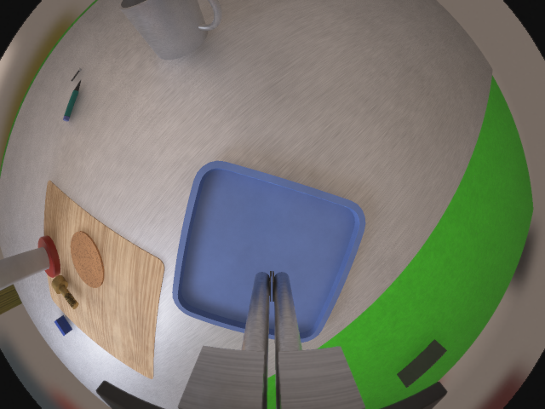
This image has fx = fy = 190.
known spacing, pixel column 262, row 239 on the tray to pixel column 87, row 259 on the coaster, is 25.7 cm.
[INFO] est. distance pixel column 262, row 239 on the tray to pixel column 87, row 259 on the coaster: 25.7 cm.
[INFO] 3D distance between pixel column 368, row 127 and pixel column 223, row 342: 30.4 cm.
